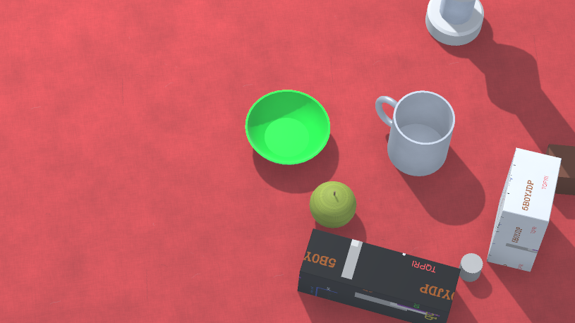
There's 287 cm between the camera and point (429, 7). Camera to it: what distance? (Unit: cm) Seen from the camera, point (429, 7) lies at a depth of 287 cm.
